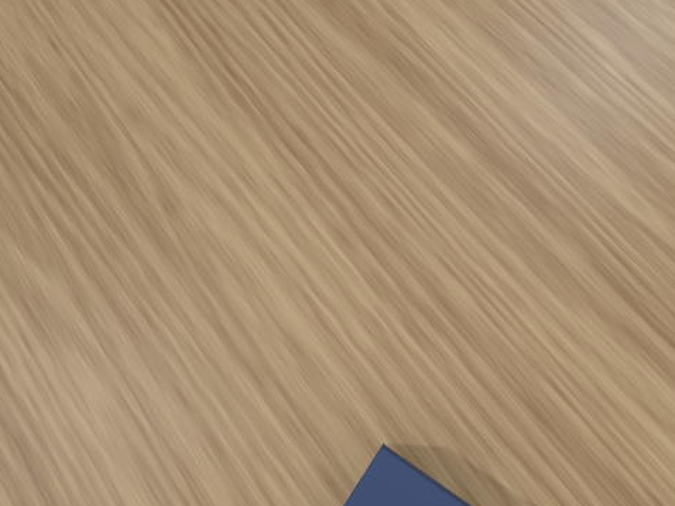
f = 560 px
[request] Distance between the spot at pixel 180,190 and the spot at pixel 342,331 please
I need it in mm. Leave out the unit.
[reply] 91
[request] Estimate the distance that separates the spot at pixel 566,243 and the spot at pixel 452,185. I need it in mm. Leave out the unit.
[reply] 47
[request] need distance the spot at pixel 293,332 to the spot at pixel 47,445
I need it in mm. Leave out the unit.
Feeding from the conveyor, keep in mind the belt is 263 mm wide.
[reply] 104
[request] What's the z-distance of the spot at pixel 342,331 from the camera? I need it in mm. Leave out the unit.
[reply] 209
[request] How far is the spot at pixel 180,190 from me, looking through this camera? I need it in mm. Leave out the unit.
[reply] 232
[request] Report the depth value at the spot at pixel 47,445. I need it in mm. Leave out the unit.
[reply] 205
